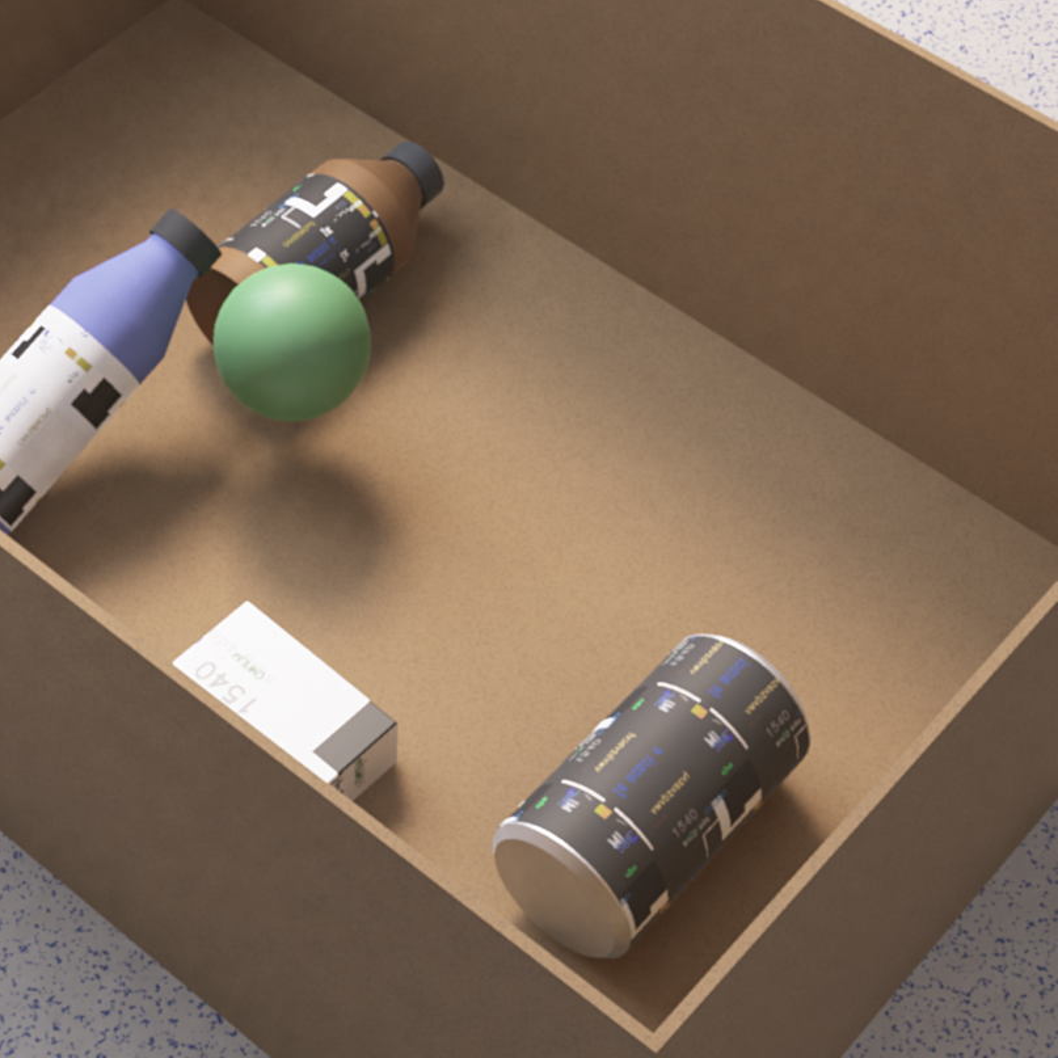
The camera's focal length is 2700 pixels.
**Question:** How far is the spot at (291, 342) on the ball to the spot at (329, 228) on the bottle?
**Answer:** Roughly 4 inches.

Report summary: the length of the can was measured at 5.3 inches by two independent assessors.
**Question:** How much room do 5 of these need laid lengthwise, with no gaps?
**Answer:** 26.5 inches.

